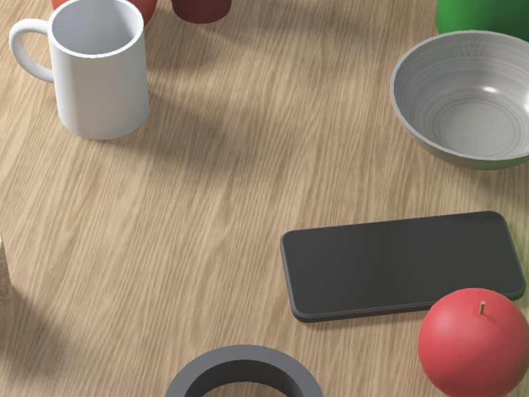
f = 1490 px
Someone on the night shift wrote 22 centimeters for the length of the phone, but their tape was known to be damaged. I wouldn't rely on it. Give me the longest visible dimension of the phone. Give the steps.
Distance from the camera ≈ 100.0 cm
Edges: (286, 278), (516, 253)
Size in pixels = √((516 - 286)² + (278 - 253)²) = 231 px
True size = distance from the camera · size in pixels / focal length = 100.0 · 231 / 1490 = 15.5 cm
